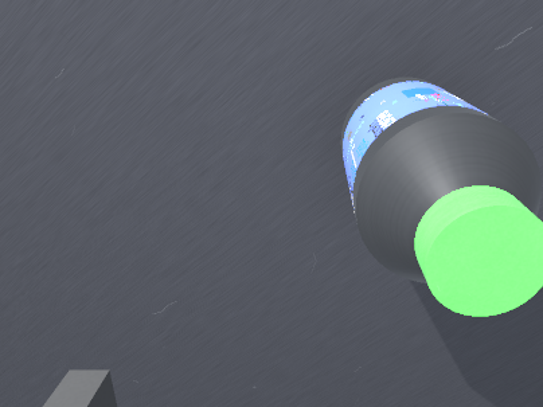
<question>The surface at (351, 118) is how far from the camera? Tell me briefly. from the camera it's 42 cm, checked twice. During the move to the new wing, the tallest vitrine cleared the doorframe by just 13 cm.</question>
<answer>42 cm, as you mentioned.</answer>
